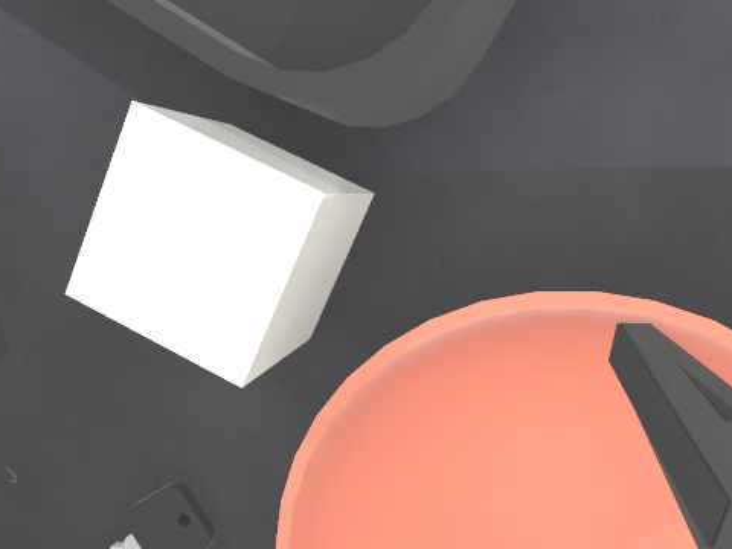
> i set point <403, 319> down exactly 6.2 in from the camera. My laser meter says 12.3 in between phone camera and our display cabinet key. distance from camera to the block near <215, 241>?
4.7 in.
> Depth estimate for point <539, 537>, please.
6 in.
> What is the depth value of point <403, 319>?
6.2 in.
